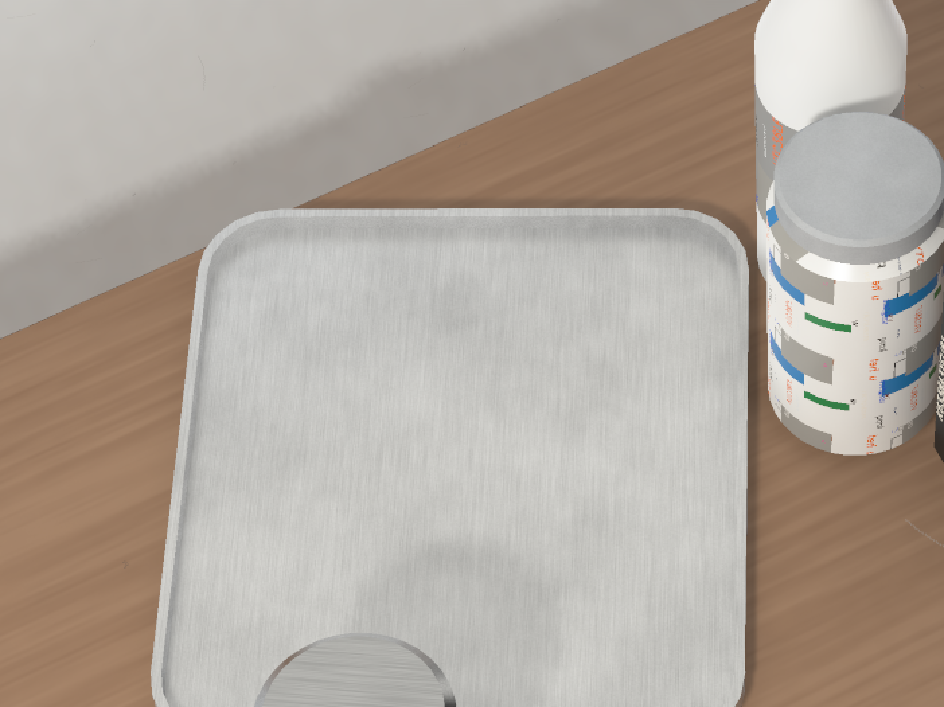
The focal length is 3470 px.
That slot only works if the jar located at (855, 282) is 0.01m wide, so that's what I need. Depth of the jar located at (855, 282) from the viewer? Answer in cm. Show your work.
True size ≈ 6.9 cm
Edges: (767, 283), (943, 283)
Size in the image = 943 - 767 = 176 px
Distance = focal length · true size / size in the image = 3470 · 6.9 / 176 = 136.0 cm
